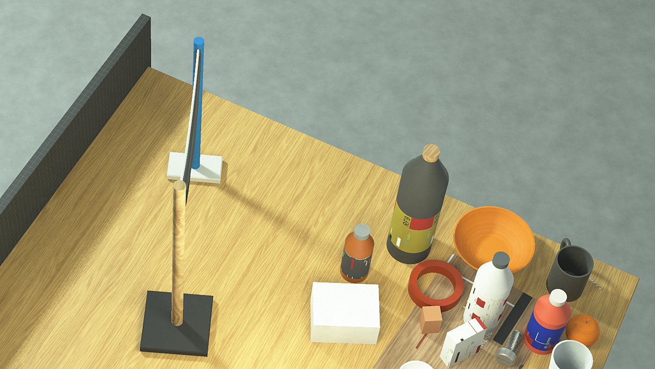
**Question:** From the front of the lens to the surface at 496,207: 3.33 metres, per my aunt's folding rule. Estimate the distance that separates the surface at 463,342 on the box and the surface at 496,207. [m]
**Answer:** I get 0.4 metres.

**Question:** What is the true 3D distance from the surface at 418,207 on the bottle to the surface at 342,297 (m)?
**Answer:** 0.25 metres

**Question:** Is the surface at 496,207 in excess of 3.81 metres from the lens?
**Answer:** Nope.

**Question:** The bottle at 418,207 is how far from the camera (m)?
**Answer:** 3.1 metres.

